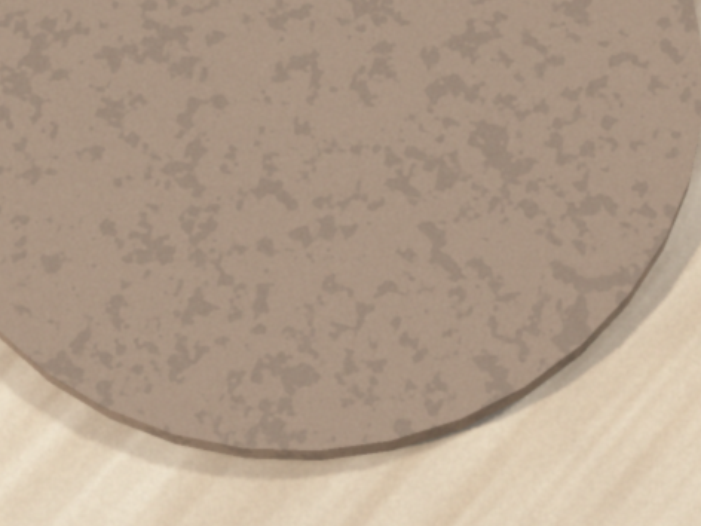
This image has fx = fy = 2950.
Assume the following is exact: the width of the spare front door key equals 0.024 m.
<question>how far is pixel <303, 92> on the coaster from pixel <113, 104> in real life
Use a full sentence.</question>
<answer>The distance from pixel <303, 92> on the coaster to pixel <113, 104> is 0.025 m.</answer>
